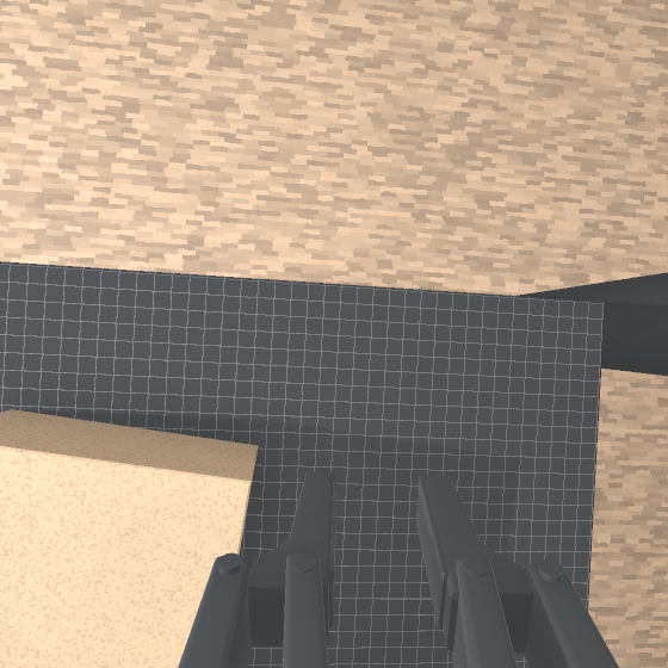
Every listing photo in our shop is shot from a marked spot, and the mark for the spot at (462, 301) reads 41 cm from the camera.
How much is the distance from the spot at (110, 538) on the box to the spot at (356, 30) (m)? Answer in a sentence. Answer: A straight line from the spot at (110, 538) on the box to the spot at (356, 30) would be 1.27 metres long.
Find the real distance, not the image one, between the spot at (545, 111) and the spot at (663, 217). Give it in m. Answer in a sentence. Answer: The Euclidean distance from the spot at (545, 111) to the spot at (663, 217) measures 0.411 metres.
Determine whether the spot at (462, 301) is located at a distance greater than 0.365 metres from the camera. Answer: Yes.
